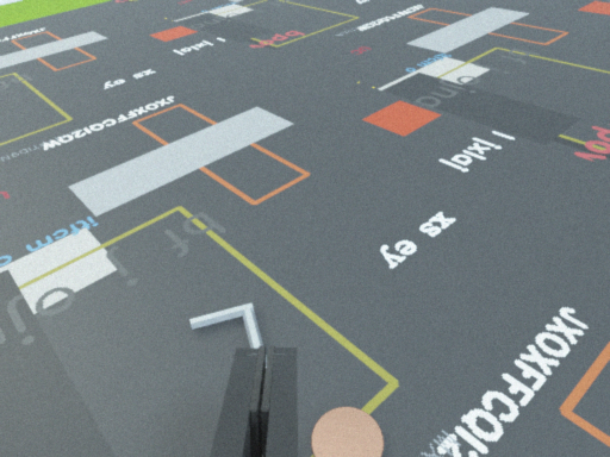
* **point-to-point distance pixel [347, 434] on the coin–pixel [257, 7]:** 51.4 cm.
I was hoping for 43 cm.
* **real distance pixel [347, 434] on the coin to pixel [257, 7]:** 51.4 cm.
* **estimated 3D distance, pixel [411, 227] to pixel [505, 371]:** 7.9 cm.
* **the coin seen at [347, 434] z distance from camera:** 14.1 cm.
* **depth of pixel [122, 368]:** 16.8 cm.
